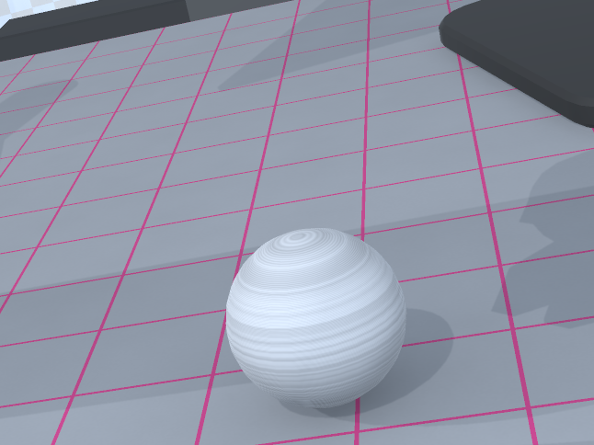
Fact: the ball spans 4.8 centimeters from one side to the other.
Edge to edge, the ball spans 4.8 centimeters.
